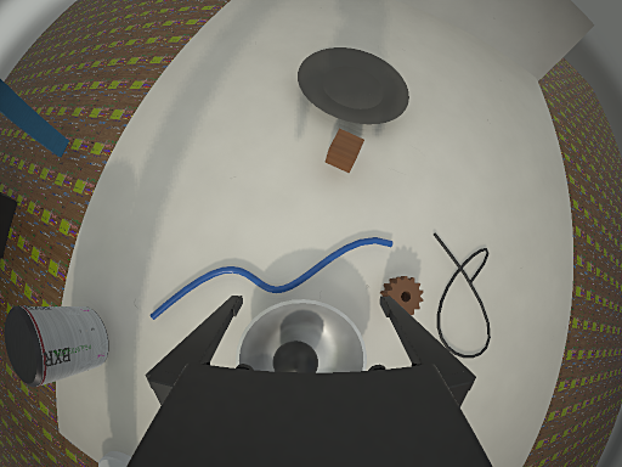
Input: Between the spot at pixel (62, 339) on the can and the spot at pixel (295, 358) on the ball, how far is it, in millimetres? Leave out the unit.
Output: 216
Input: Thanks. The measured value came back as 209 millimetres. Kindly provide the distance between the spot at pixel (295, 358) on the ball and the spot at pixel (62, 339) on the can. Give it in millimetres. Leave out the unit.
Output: 209
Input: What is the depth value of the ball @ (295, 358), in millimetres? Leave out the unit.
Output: 180
